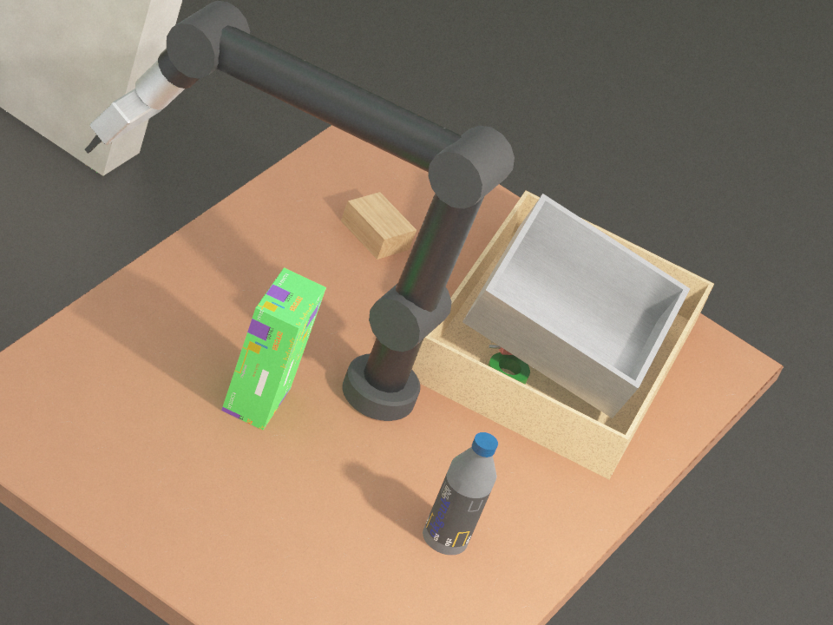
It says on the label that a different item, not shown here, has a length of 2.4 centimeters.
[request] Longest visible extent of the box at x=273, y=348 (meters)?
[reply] About 0.2 m.
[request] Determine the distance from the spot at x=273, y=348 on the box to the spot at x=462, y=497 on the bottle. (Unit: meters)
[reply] About 0.3 m.
